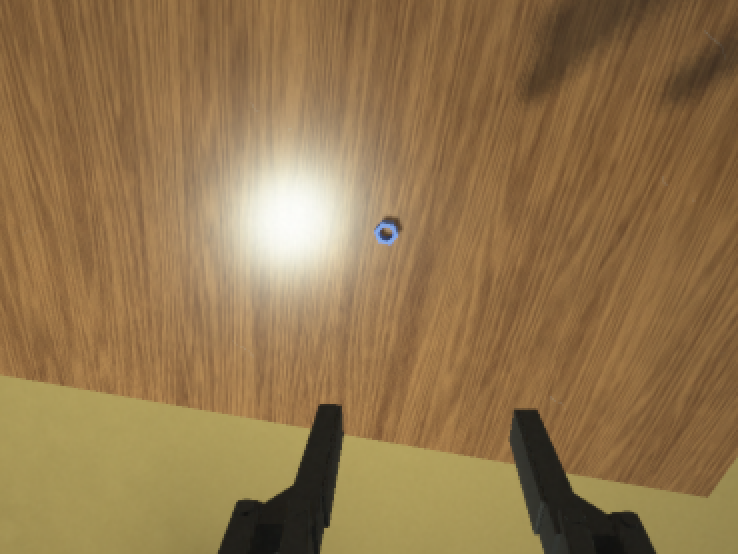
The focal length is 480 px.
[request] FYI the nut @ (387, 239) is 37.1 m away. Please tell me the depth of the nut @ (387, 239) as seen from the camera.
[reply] It looks closer to 37.1 cm, so I'd double-check that 37.1 m.
